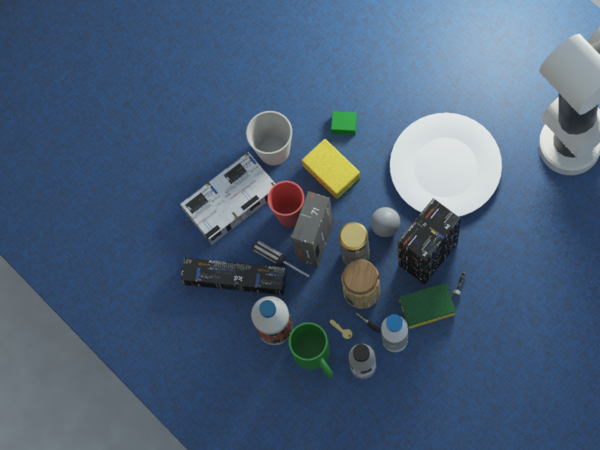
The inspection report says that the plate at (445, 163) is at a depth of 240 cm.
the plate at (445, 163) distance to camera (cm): 240
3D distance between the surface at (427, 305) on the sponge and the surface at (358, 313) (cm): 12
